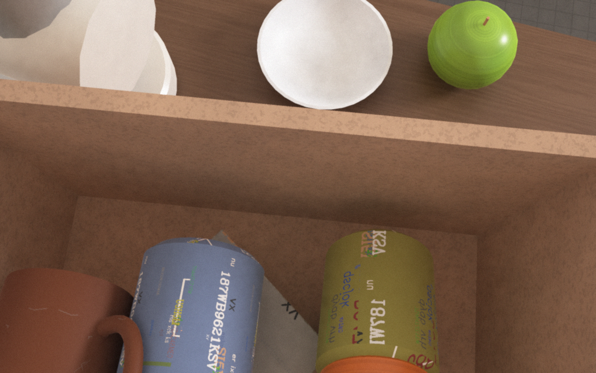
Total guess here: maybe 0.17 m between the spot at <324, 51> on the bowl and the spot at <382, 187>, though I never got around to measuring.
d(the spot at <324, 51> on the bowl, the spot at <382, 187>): 0.21 m
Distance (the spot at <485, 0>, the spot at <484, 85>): 0.91 m
